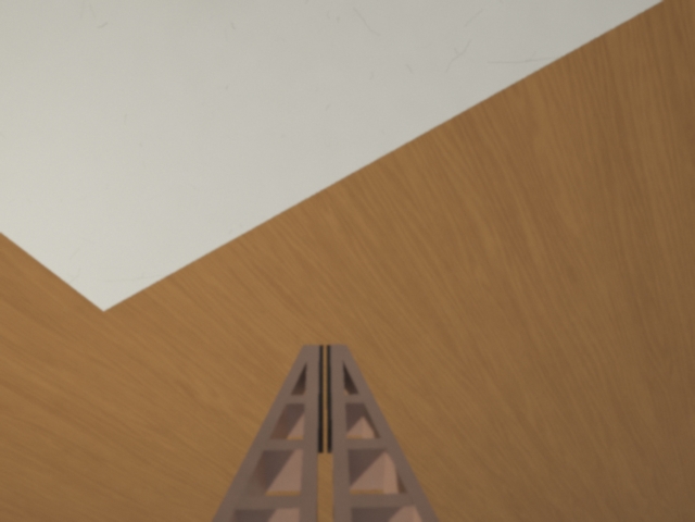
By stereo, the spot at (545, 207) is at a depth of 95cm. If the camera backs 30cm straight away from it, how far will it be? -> 125cm
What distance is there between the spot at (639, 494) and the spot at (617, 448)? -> Approx. 31.7cm
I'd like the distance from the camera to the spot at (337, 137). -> Approx. 31.6cm
